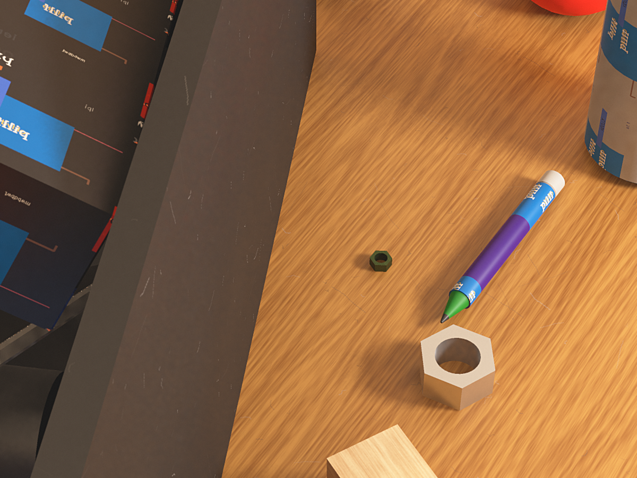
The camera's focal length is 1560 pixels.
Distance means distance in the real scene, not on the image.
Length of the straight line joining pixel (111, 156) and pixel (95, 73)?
~4.6 centimeters
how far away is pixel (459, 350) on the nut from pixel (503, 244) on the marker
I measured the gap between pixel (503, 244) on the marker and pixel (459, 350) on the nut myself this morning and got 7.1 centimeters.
7.1 centimeters
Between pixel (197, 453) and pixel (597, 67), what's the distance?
~31.6 centimeters
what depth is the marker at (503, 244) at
~79 centimeters
